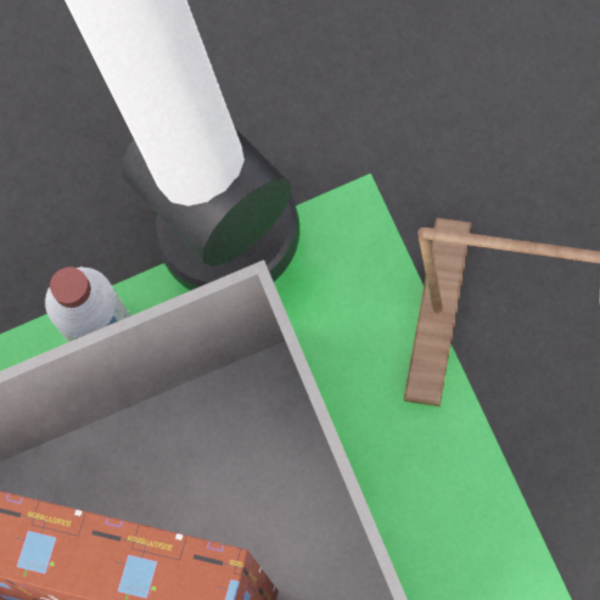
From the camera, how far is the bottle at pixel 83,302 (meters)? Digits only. 1.55
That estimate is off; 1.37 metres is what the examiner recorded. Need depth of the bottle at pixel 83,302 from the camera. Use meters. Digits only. 1.37
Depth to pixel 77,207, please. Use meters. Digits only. 1.5
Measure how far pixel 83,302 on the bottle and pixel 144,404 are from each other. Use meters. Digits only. 0.11
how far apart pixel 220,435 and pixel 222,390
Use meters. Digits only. 0.03
